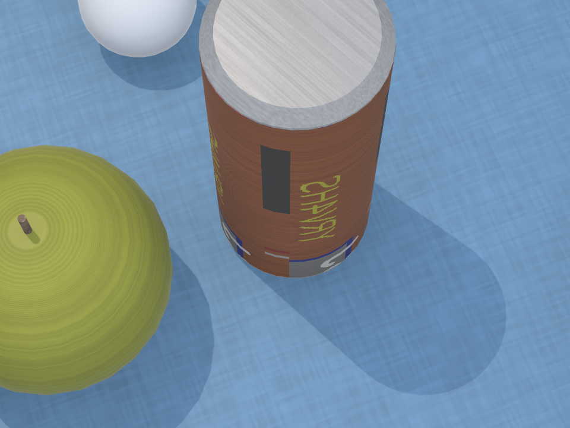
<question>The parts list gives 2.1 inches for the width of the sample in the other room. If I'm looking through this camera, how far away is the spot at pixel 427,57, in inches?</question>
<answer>20.2 inches.</answer>
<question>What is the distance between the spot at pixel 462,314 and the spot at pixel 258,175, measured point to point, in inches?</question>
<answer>4.6 inches.</answer>
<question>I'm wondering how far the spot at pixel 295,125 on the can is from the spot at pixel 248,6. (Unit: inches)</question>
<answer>1.4 inches.</answer>
